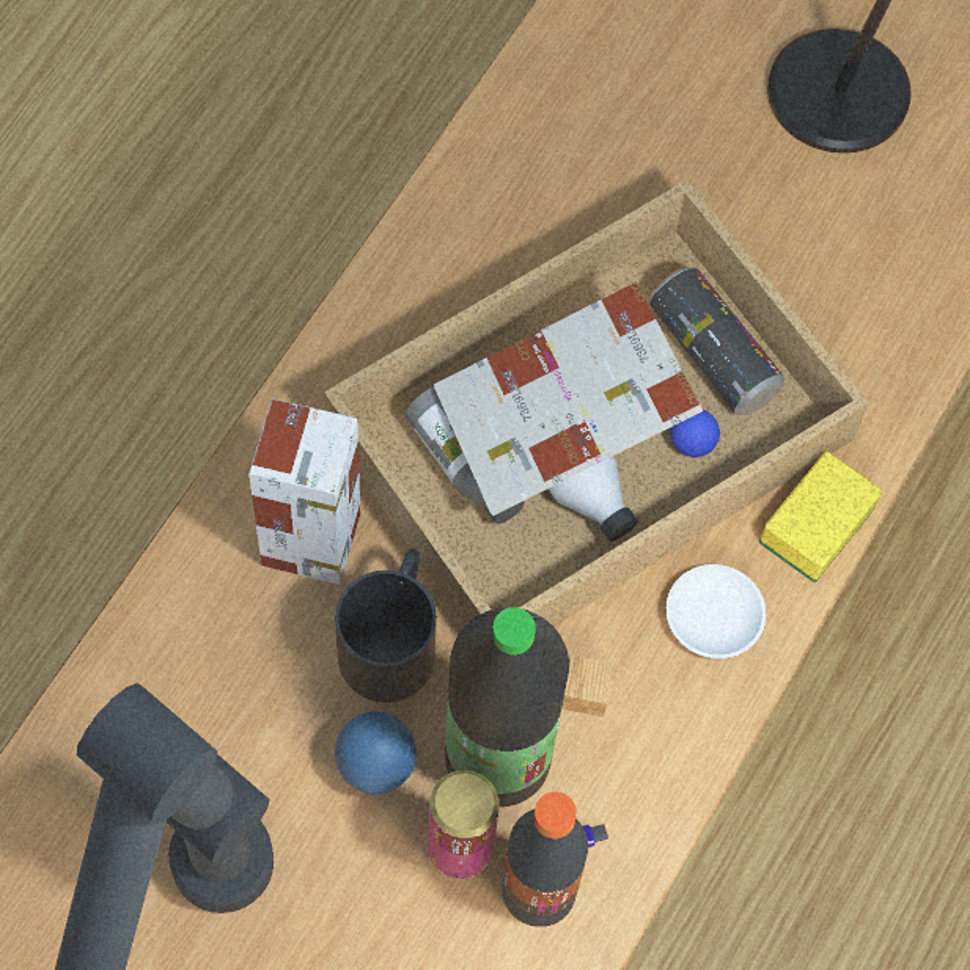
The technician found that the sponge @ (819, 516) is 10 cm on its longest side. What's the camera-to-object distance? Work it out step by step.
Physical size = 10.0 cm, as given
Edge pixels: (784, 561), (855, 472)
Size in the image = √((855 - 784)² + (561 - 472)²) = 114 px
Focal length ≈ 2440 px
Distance from the camera = focal length · physical size / size in the image = 2440 · 10.0 / 114 = 214.0 cm
